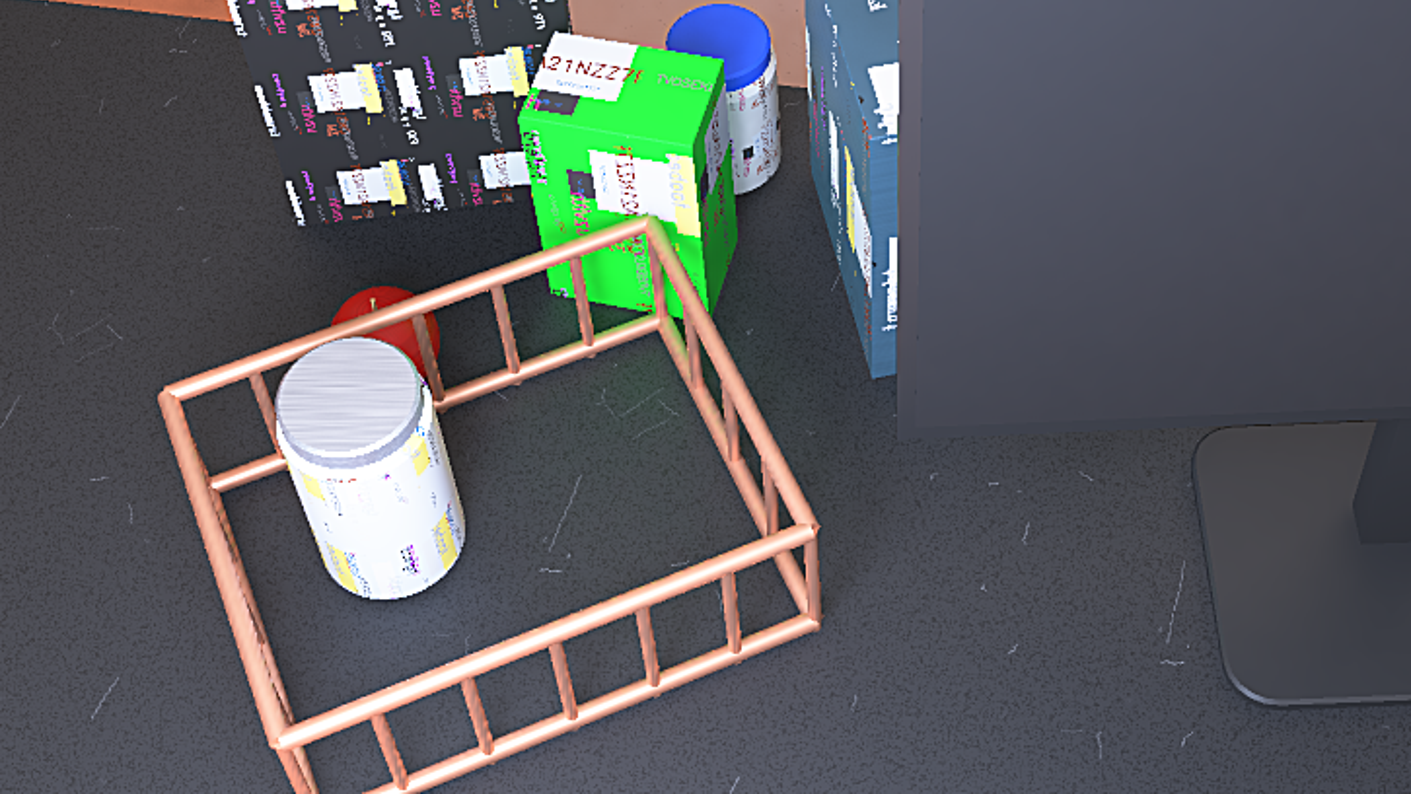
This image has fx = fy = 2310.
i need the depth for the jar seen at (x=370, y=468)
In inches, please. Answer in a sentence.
The jar seen at (x=370, y=468) sits 45.2 inches from the camera.
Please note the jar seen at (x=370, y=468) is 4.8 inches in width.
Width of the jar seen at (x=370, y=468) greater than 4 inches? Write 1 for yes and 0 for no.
1
